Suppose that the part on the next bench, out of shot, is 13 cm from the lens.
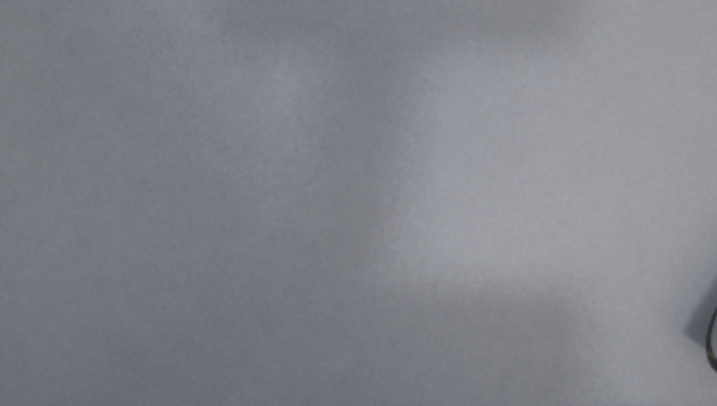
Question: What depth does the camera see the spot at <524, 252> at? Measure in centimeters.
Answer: about 13.1cm

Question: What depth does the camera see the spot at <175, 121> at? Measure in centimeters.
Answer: about 13.3cm

